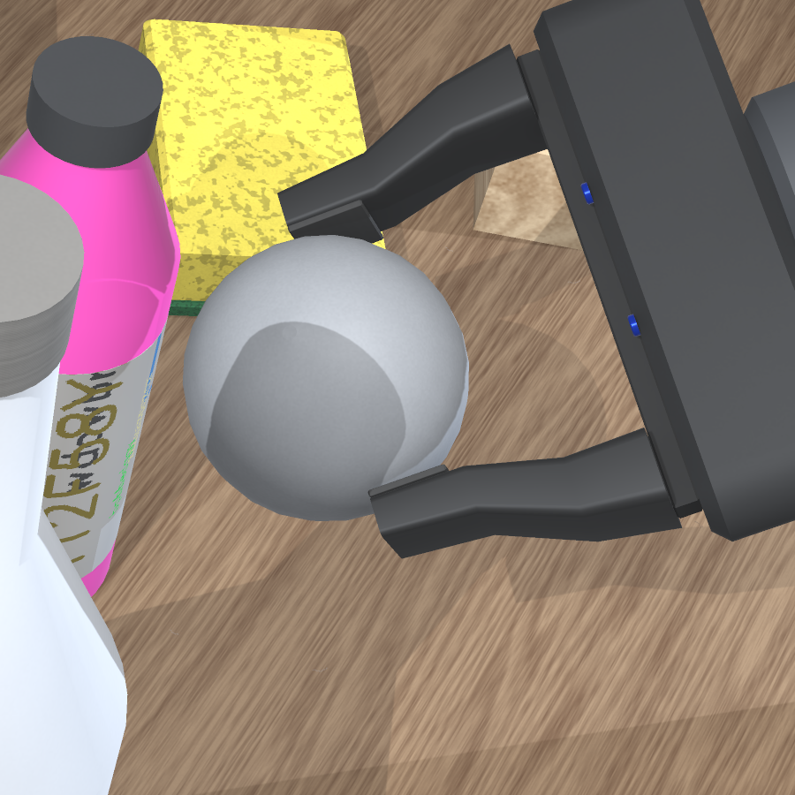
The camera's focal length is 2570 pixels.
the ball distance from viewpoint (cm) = 57
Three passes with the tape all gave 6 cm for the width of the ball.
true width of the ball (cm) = 6
